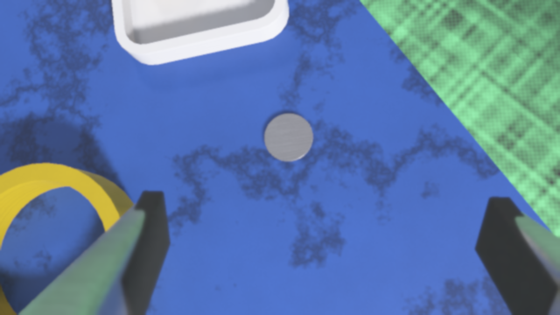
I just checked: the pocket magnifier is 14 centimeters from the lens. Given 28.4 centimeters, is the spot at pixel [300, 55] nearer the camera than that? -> yes
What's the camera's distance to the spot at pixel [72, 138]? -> 24.8 centimeters or so.
